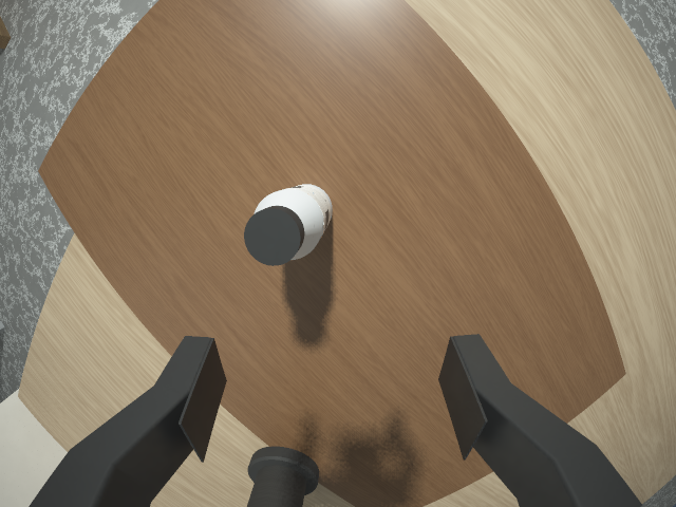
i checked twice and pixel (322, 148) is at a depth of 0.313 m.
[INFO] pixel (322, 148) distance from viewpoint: 0.313 m
